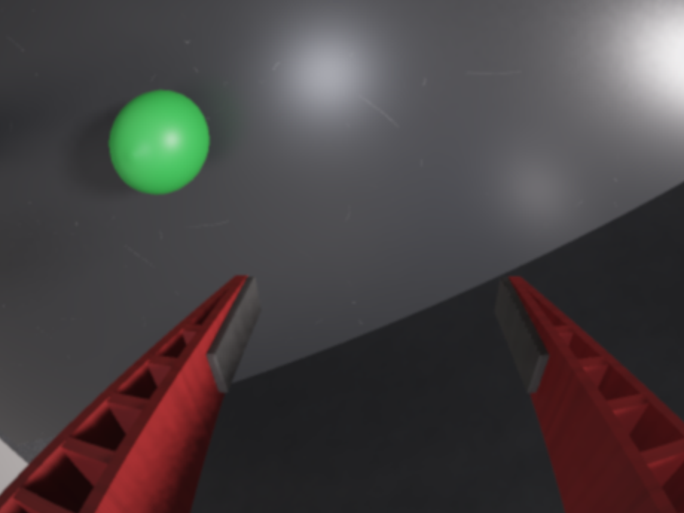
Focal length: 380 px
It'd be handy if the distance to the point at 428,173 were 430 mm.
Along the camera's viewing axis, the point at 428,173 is 253 mm out.
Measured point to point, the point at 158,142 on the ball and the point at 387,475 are 528 mm apart.
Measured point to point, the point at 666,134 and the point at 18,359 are 809 mm apart.
